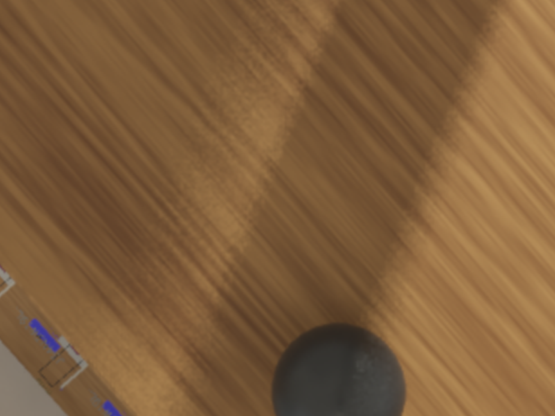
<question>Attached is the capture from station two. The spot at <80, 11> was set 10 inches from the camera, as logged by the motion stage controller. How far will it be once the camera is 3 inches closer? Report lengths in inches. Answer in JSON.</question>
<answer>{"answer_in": 7}</answer>
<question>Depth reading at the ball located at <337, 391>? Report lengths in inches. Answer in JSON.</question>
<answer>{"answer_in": 8.2}</answer>
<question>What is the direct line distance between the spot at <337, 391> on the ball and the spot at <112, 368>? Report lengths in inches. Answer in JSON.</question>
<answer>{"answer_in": 3.4}</answer>
